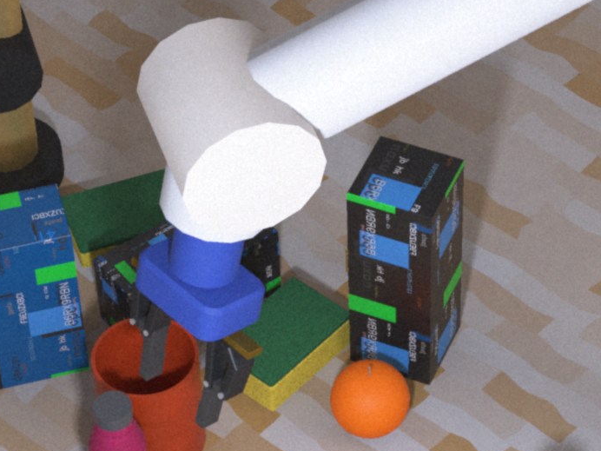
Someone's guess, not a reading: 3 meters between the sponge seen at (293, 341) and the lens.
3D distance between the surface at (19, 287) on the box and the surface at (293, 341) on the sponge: 0.24 meters
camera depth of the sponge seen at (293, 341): 2.21 meters
